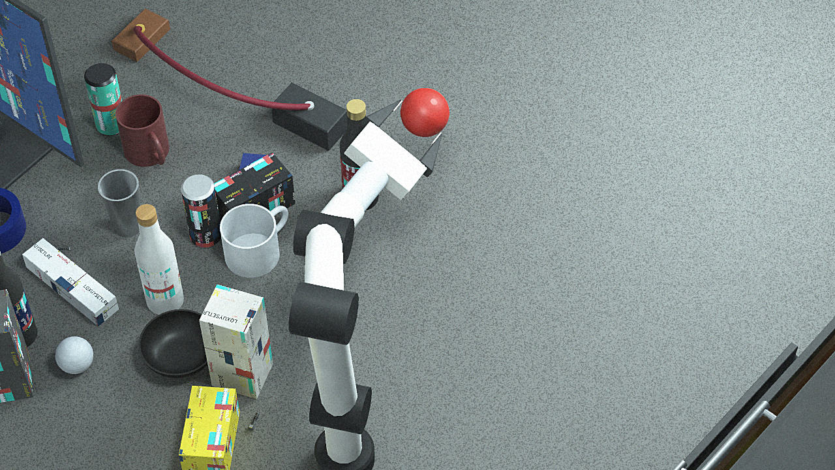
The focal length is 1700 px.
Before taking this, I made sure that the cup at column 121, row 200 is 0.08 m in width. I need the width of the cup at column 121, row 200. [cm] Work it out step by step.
Actual size = 8.0 cm (given)
No estimate is needed, so the answer is 8.0 cm.
